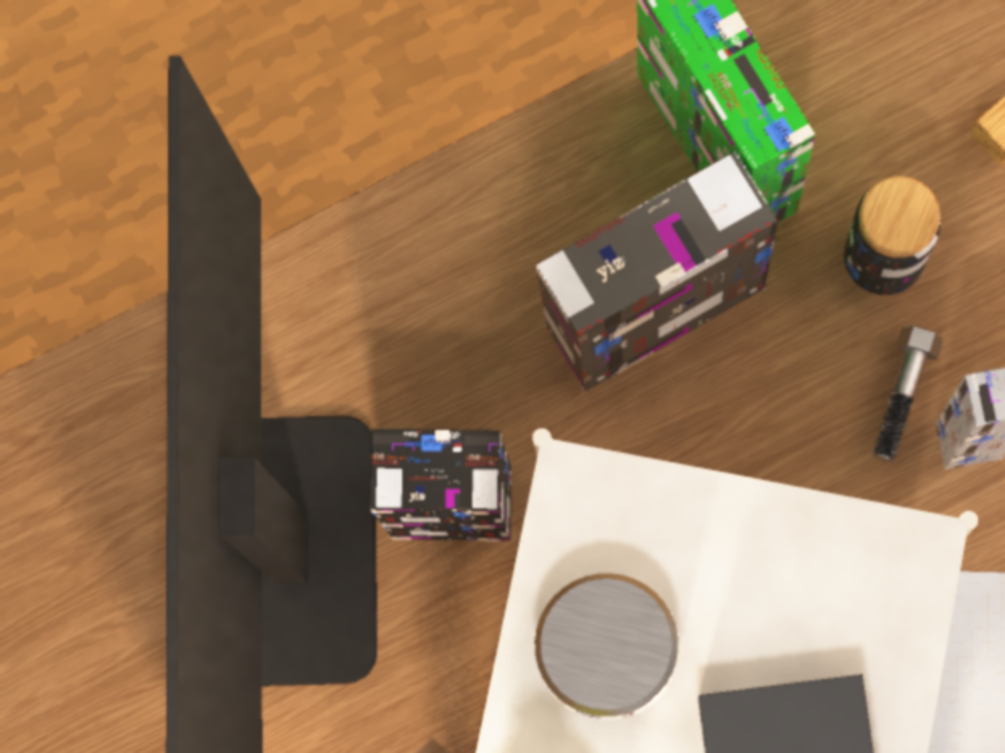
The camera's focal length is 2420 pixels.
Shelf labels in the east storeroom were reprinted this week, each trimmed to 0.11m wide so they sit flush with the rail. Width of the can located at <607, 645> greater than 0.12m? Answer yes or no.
no
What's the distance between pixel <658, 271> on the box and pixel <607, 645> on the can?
0.45m
